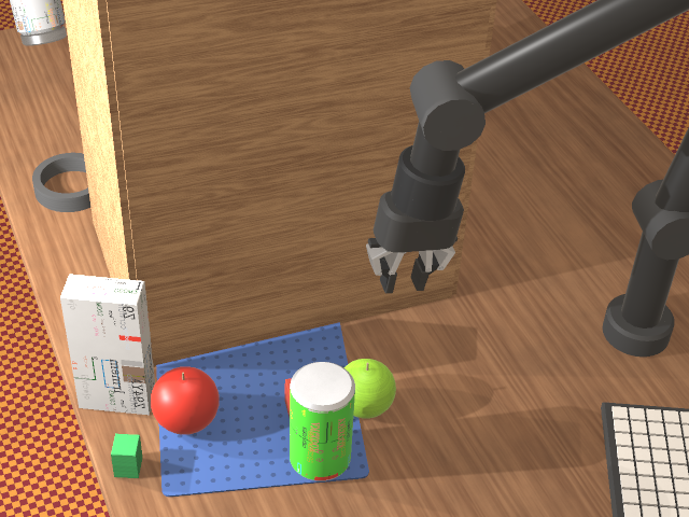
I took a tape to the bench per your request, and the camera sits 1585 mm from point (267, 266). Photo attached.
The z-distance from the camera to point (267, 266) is 1585 mm.
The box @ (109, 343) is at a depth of 1488 mm.
